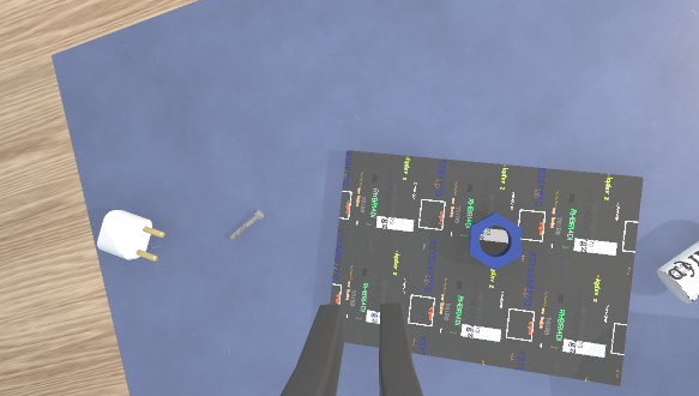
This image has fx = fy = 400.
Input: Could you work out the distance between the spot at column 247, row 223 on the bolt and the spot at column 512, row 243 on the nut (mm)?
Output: 195 millimetres
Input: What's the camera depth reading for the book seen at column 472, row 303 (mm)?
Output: 267 millimetres
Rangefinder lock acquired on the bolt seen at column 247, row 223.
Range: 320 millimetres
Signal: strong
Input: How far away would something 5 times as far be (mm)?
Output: 1600 millimetres
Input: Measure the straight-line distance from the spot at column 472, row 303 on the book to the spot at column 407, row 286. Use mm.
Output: 47 millimetres
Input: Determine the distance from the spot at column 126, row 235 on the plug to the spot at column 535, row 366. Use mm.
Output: 310 millimetres
